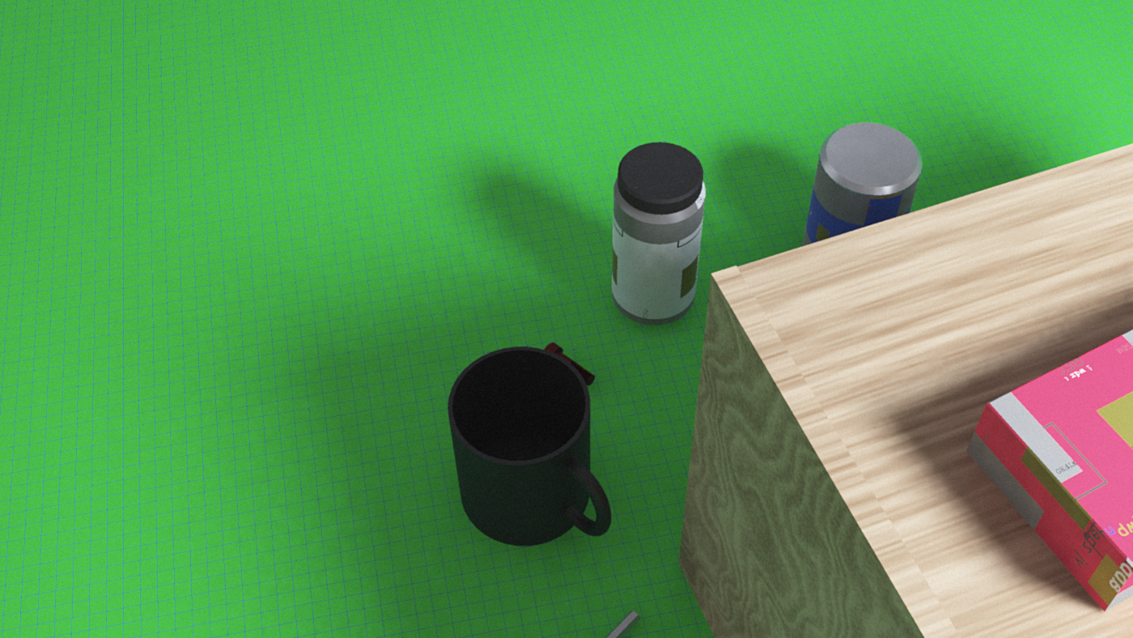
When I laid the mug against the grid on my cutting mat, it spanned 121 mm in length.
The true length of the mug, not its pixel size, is 121 mm.
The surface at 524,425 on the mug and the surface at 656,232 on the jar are 148 mm apart.
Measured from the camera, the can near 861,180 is 852 mm away.
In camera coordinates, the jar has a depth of 825 mm.
